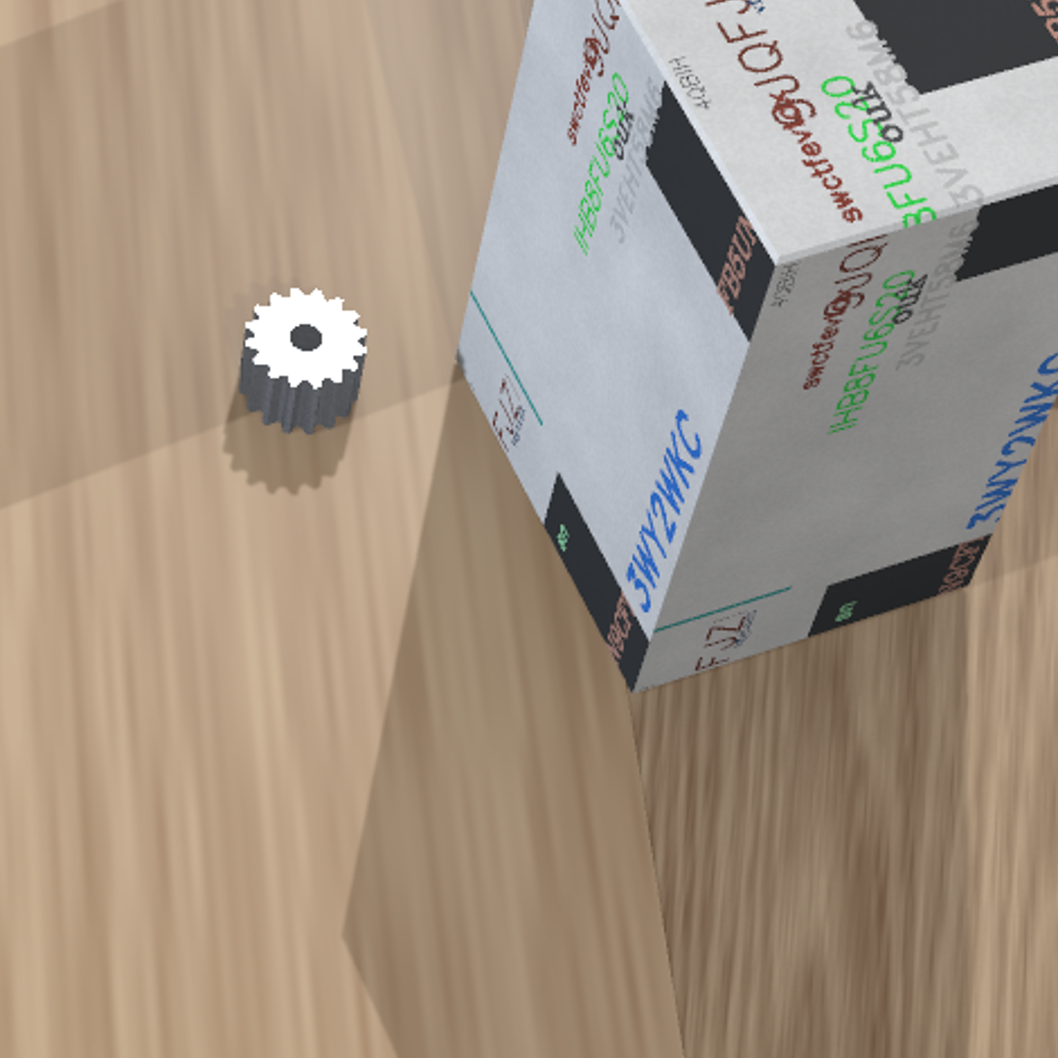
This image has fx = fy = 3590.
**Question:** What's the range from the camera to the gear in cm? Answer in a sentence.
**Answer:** The range from the camera to the gear is 63.9 cm.

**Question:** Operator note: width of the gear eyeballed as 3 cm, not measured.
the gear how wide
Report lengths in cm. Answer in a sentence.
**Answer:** The true width of the gear is 2.1 cm.

